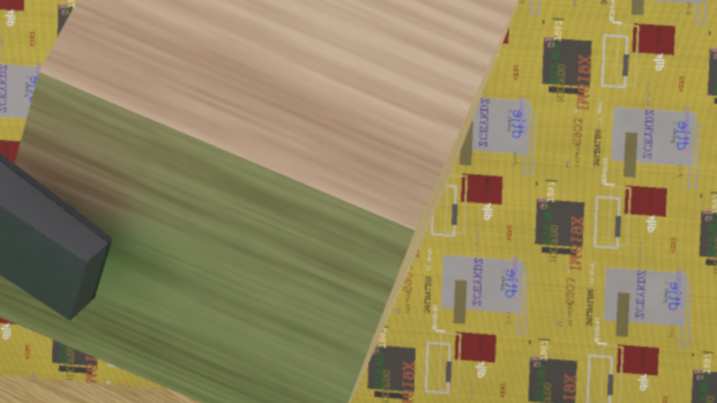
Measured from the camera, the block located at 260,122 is 20.3in away.
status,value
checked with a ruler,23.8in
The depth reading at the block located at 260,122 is 23.8in.
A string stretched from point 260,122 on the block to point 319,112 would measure 0.4in.
